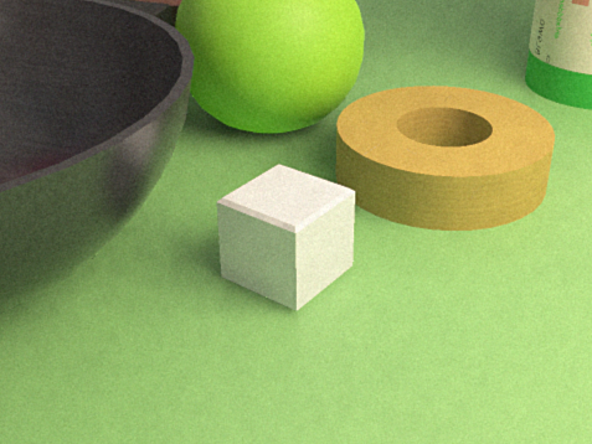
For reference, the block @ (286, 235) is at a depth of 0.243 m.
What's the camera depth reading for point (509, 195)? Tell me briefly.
Depth: 0.294 m.
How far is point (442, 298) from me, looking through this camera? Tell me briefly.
0.262 m from the camera.
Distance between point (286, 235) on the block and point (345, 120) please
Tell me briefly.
I get 0.097 m.
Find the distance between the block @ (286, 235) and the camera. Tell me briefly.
It's 0.243 m away.
